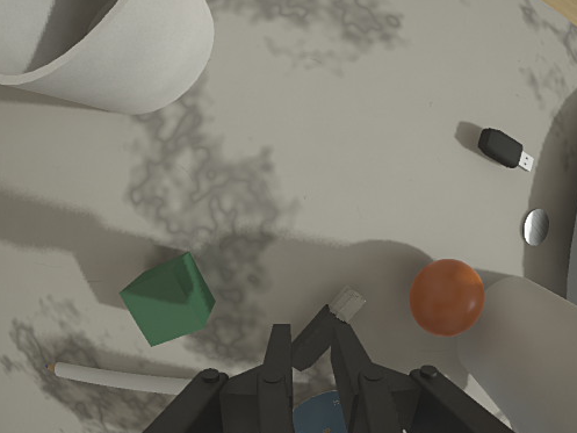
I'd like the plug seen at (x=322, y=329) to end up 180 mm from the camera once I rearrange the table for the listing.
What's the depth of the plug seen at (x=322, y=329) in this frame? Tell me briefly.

I'd say 156 mm.

